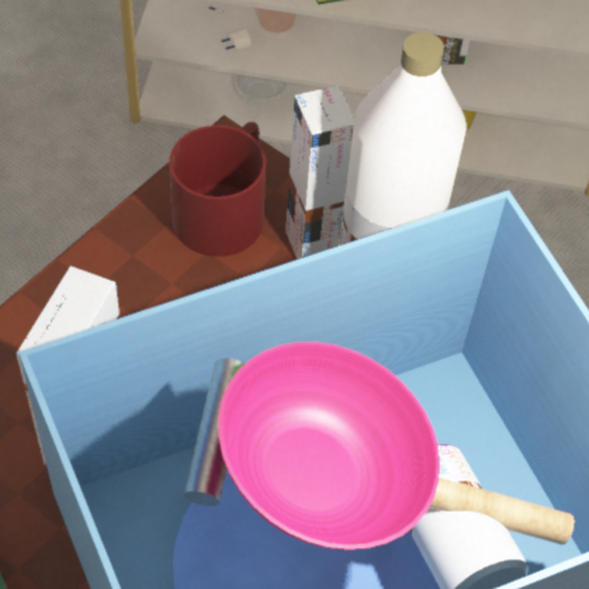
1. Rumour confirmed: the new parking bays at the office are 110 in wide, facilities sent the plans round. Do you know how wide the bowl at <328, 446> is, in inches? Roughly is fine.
6 in.
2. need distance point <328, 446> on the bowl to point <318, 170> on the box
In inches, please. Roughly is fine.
12 in.
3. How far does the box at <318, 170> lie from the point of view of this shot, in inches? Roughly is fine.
45 in.
